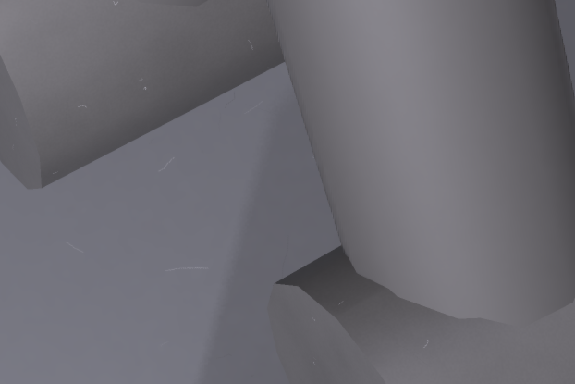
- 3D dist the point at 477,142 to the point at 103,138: 0.128 meters
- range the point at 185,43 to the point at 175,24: 0.009 meters
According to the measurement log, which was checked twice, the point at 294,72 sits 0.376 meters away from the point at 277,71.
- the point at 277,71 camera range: 0.885 meters
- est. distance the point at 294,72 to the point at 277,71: 0.376 meters
